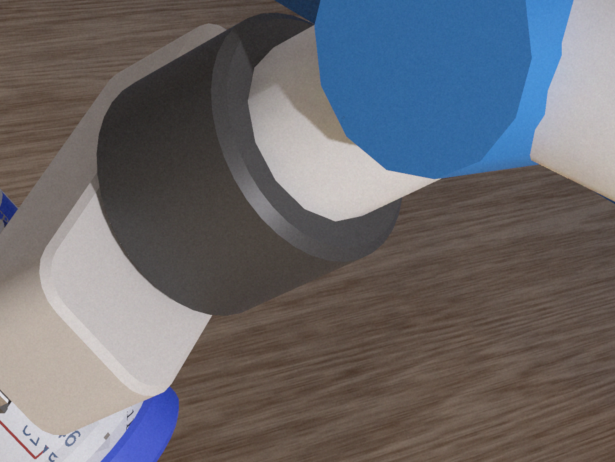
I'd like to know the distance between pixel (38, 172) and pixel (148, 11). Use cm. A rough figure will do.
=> 58
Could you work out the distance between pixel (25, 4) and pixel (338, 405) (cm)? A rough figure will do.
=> 85
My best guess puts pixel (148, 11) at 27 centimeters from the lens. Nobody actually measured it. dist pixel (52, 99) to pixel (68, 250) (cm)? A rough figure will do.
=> 241
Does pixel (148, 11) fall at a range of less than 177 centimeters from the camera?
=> no
